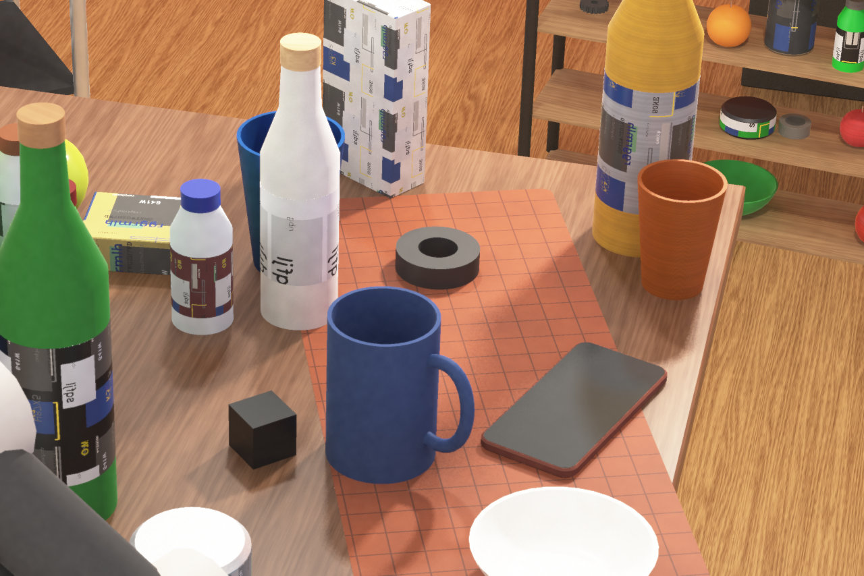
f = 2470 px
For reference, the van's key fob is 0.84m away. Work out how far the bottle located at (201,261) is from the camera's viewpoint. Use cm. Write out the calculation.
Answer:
True size: about 12.2 cm
Opposite edges: (200, 179), (202, 334)
Size in the image = sqrt((202 - 200)^2 + (334 - 179)^2) = 155 px
Distance = focal length * true size / size in the image = 2470 * 12.2 / 155 = 194.4 cm
